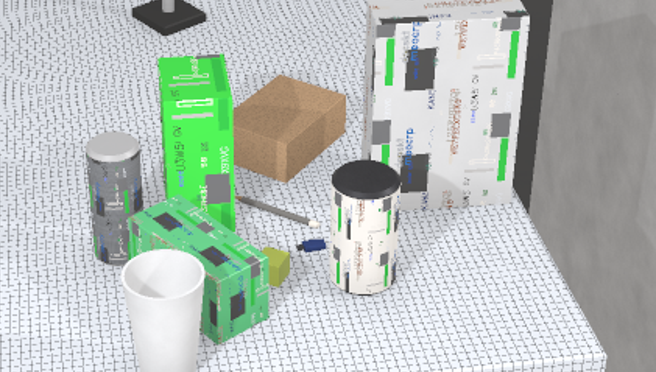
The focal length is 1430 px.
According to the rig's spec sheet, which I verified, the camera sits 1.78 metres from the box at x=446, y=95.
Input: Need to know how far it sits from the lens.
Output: 1.78 metres
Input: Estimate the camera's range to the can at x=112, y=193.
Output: approx. 1.69 metres
